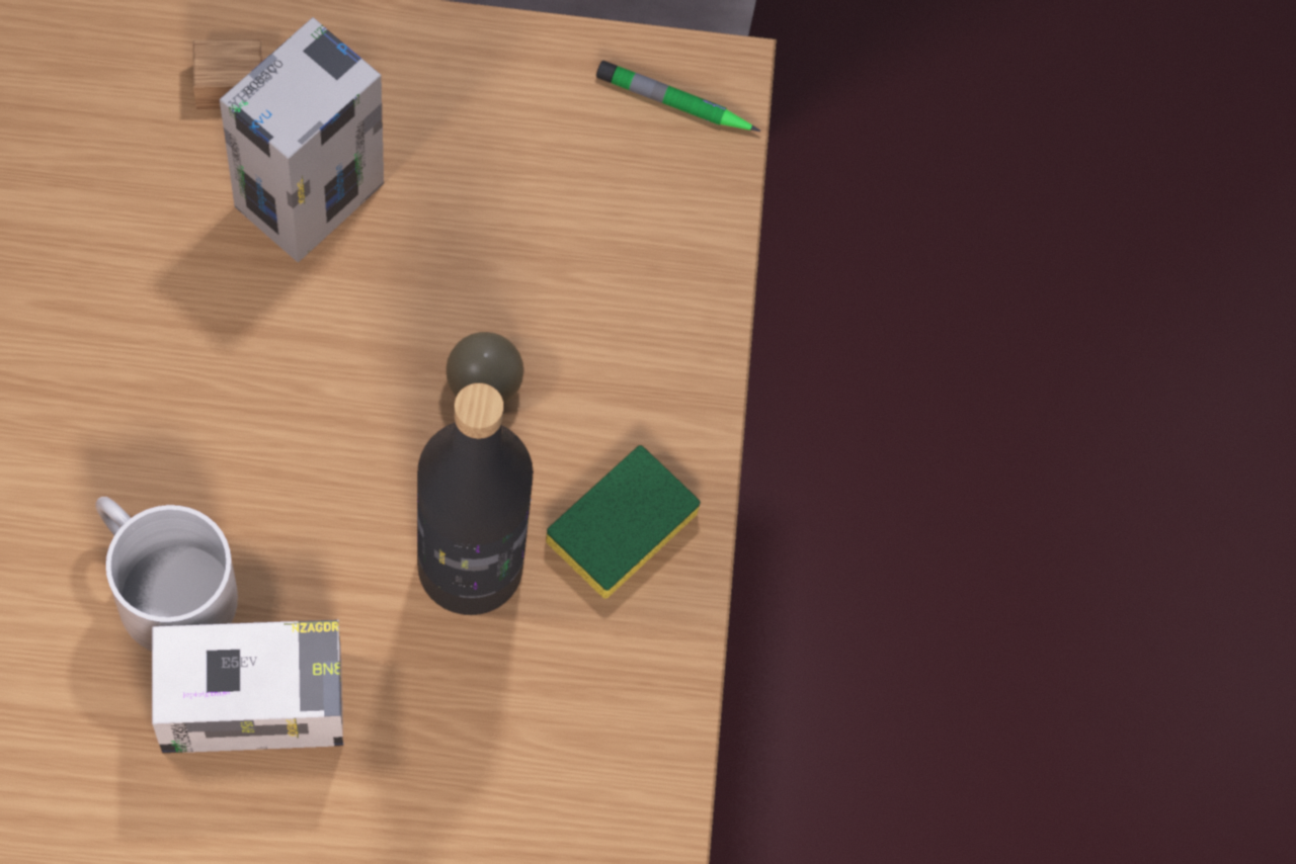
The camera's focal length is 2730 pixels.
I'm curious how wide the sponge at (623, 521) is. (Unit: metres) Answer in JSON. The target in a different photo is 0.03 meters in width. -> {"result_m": 0.07}
